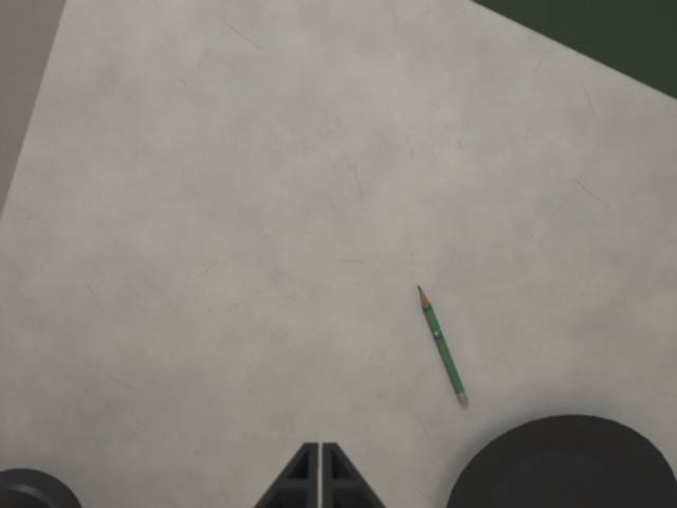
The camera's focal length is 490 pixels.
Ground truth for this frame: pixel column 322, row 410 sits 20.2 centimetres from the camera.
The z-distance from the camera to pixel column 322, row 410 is 20.2 centimetres.
